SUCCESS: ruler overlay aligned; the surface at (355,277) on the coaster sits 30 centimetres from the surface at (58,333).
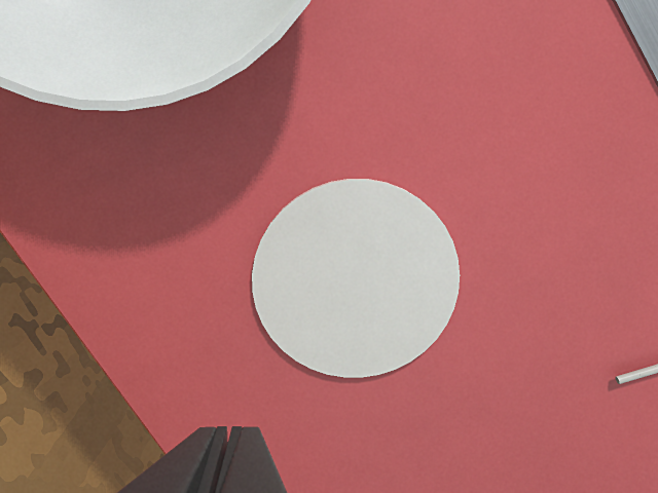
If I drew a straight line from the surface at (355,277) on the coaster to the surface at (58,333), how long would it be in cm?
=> 30 cm
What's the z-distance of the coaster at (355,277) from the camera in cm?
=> 21.7 cm
